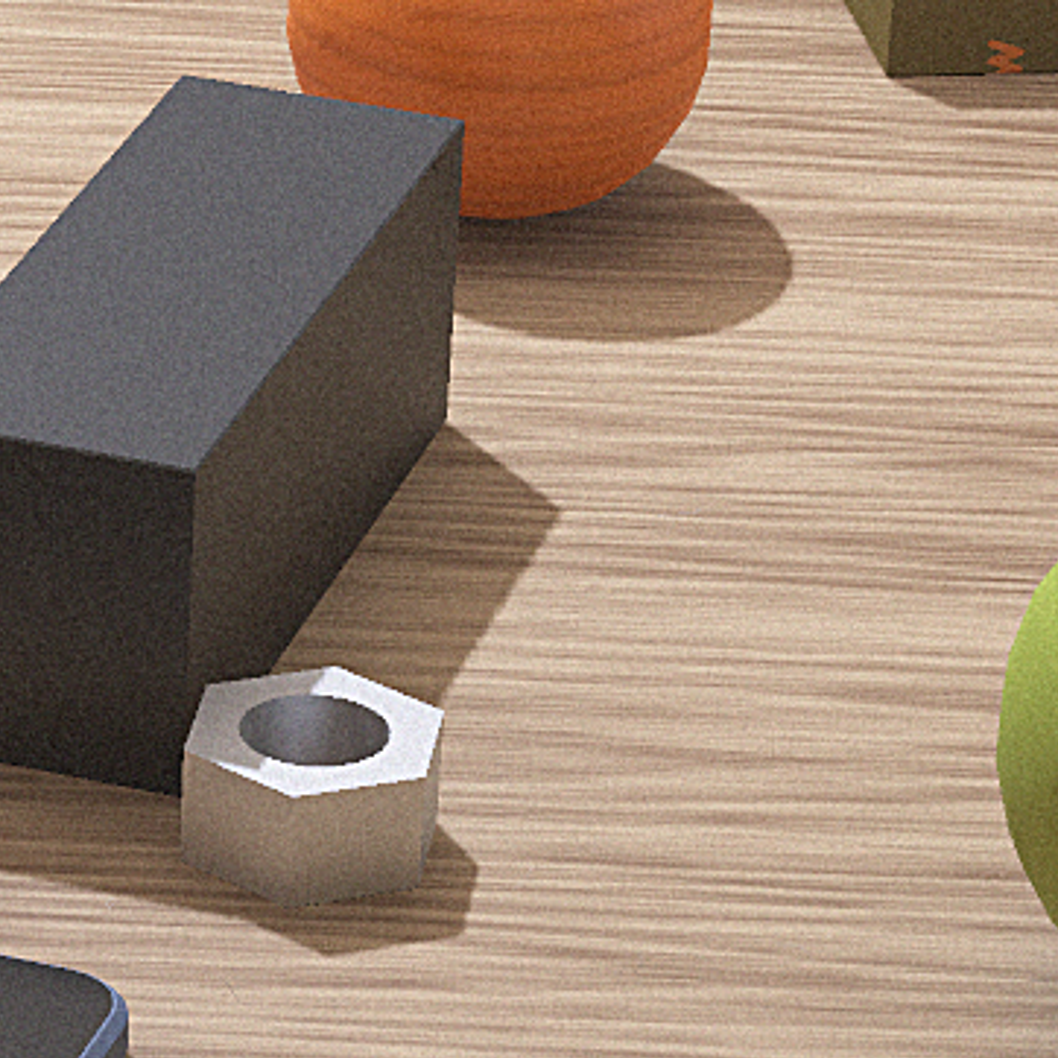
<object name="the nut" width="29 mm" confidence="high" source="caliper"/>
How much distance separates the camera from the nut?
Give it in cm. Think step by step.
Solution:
Actual size ≈ 2.9 cm (given)
Edge pixels: (185, 780), (436, 794)
Size in the image = √((436 − 185)² + (794 − 780)²) = 251 px
Focal length ≈ 6700 px
Distance = focal length × actual size / size in the image = 6700 × 2.9 / 251 = 77.4 cm
